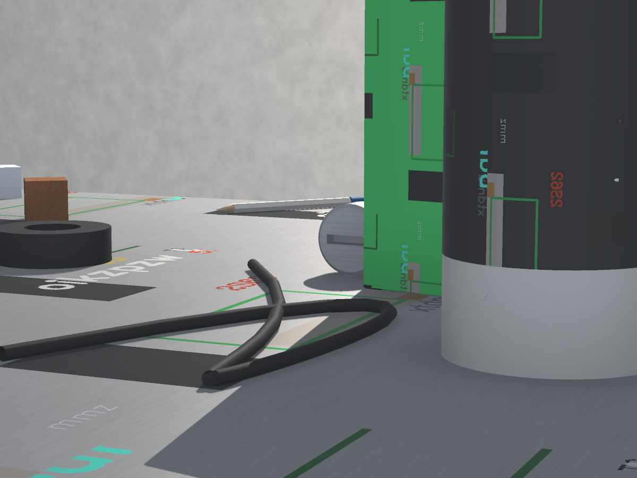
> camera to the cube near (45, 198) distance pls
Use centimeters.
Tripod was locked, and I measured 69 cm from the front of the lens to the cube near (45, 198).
69 cm
